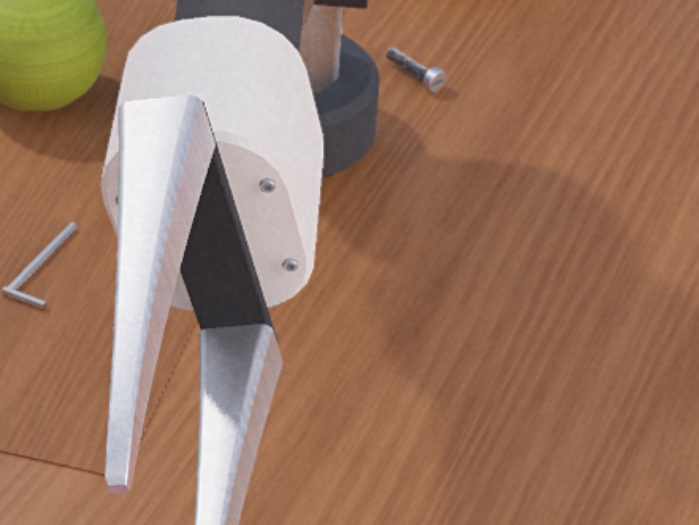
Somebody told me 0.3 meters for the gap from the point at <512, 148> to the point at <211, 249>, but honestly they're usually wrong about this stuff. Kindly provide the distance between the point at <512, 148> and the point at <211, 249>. Approximately 0.299 meters
